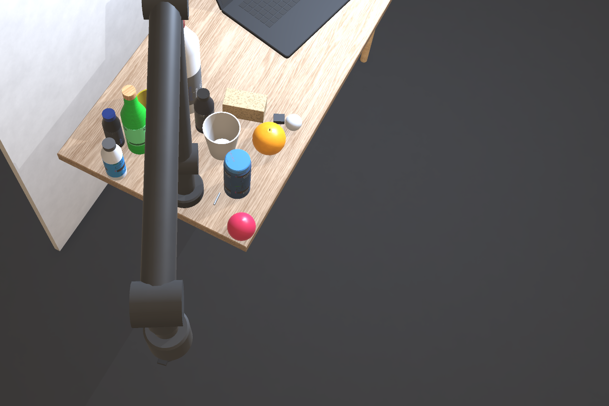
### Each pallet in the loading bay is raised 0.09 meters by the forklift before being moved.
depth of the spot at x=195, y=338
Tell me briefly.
It's 2.48 meters away.

